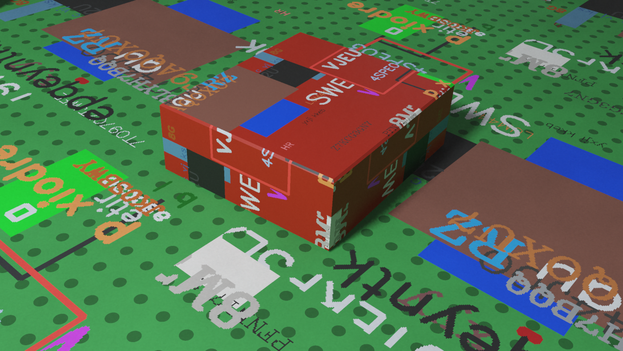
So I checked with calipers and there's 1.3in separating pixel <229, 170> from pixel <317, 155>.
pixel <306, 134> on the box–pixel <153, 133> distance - 3in
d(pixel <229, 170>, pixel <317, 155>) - 1.3in
